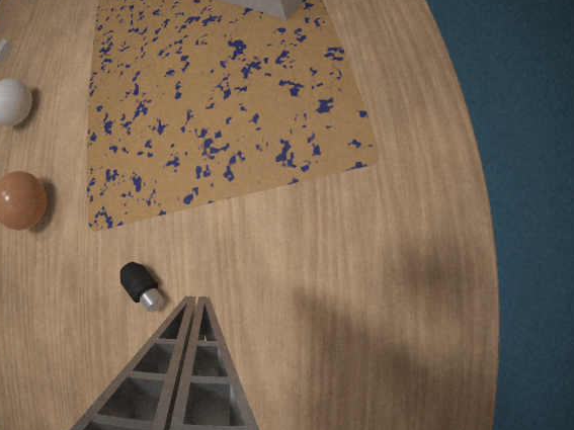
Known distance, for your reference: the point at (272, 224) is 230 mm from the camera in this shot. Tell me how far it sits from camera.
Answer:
230 mm
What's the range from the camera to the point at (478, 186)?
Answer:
about 209 mm
